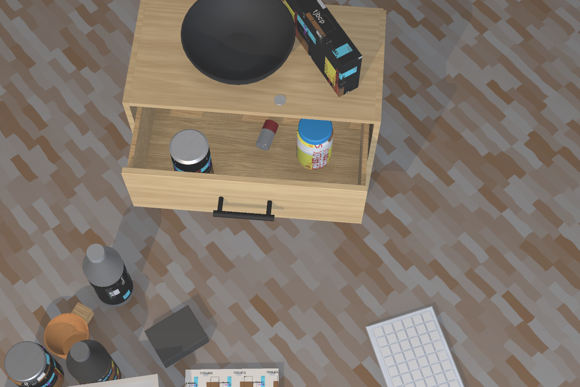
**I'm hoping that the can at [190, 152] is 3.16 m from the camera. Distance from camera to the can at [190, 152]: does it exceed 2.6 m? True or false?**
False

